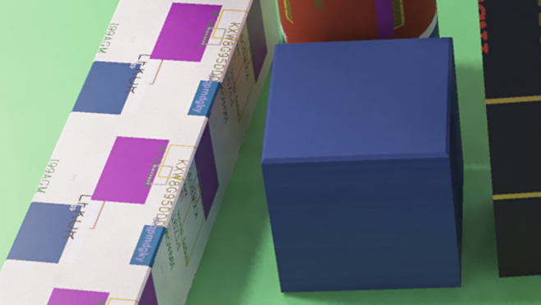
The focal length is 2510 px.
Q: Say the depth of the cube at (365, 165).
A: about 77.2 centimeters
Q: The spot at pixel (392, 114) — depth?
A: about 78.4 centimeters
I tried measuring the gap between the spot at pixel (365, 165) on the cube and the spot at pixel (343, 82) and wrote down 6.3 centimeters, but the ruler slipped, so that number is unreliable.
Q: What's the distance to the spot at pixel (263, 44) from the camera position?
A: about 88.9 centimeters
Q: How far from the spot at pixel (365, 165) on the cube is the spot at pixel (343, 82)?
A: about 3.7 centimeters
